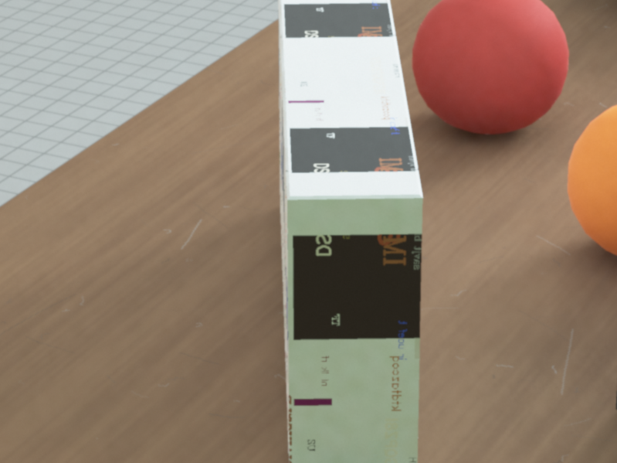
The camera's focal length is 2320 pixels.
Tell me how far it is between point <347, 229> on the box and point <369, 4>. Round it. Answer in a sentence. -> Going straight from point <347, 229> on the box to point <369, 4> covers 0.16 meters.
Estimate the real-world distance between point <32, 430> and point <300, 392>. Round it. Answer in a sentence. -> The straight-line distance between point <32, 430> and point <300, 392> is 0.09 meters.
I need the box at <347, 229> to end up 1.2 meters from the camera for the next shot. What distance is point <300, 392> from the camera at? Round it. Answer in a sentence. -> The z-distance from the camera to point <300, 392> is 0.7 meters.
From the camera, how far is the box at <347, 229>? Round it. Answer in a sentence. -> The box at <347, 229> has a depth from the camera of 0.67 meters.
